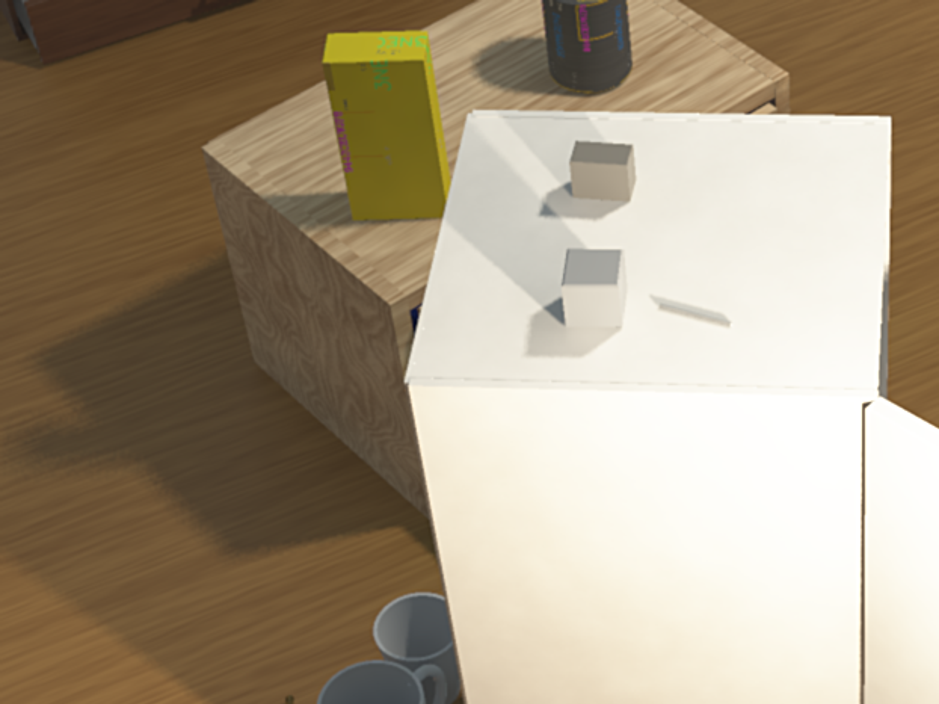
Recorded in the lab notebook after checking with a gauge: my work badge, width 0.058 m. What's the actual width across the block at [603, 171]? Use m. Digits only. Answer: 0.05
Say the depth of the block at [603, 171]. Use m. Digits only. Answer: 1.7
